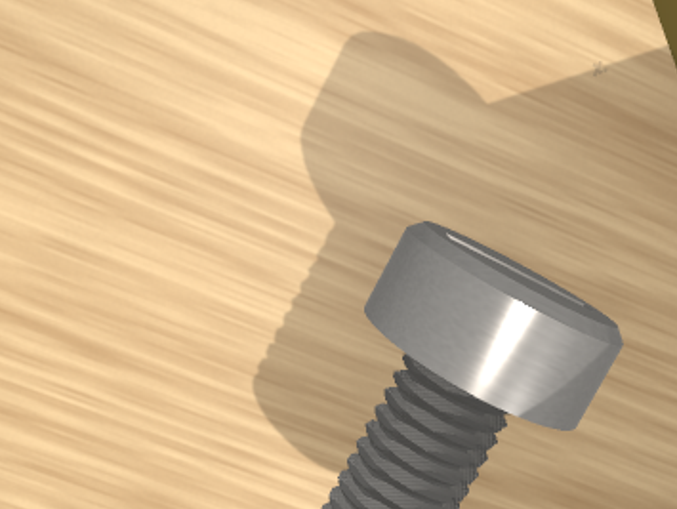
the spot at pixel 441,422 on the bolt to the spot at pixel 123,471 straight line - 6.2 cm.
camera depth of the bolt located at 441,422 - 13.4 cm.
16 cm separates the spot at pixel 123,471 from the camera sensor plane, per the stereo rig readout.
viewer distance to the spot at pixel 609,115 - 15.1 cm.
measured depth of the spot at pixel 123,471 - 16 cm.
